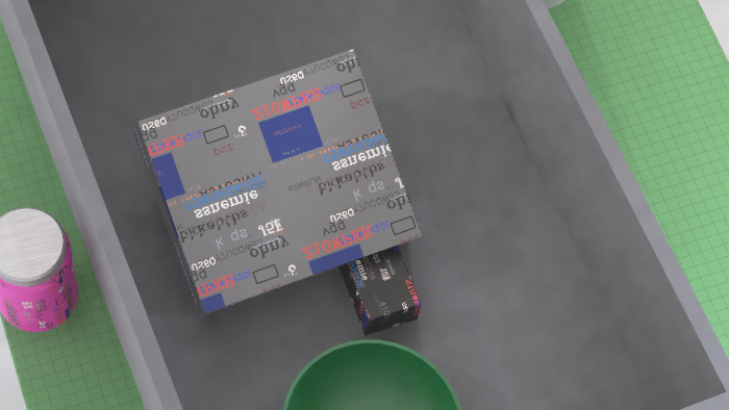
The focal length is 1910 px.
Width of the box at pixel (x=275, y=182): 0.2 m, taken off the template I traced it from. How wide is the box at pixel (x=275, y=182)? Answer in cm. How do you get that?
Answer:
True span = 20.0 cm (from the question)
No estimate is needed, so the answer is 20.0 cm.
